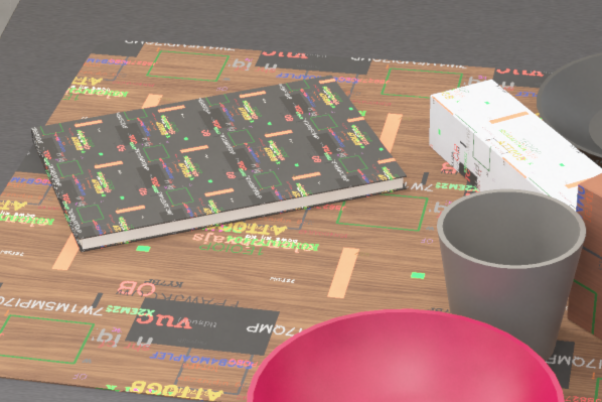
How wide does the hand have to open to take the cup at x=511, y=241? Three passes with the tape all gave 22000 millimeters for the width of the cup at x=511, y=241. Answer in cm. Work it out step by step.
22000 millimeters can't be right, so I'll go by the picture.
Depth ≈ 97.8 cm
Edge pixels: (440, 248), (571, 285)
Apparent size = √((571 − 440)² + (285 − 248)²) = 136 px
Focal length ≈ 1840 px
Physical size = depth × apparent size / focal length = 97.8 × 136 / 1840 = 7.2 cm
